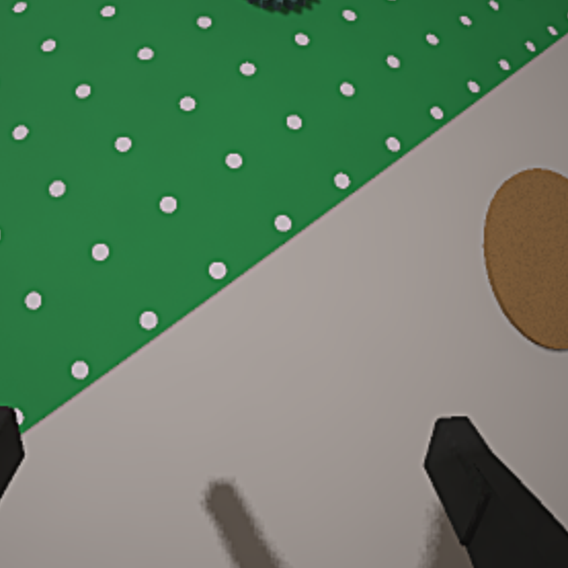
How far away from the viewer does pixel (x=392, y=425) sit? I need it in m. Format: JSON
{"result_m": 0.203}
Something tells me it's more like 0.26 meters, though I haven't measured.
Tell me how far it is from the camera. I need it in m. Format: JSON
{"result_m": 0.203}
